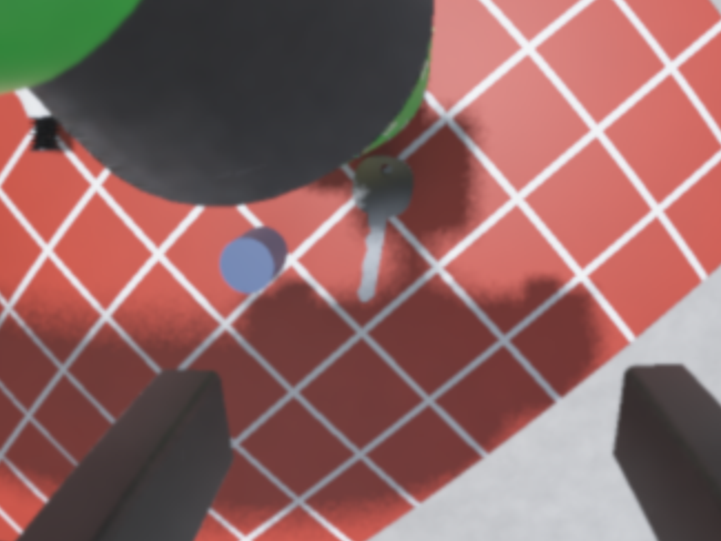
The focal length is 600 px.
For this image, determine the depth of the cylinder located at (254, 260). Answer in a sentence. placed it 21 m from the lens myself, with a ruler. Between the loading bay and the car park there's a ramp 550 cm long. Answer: I think there's been a mix-up: it looks like 20.9 cm, not 21 m.
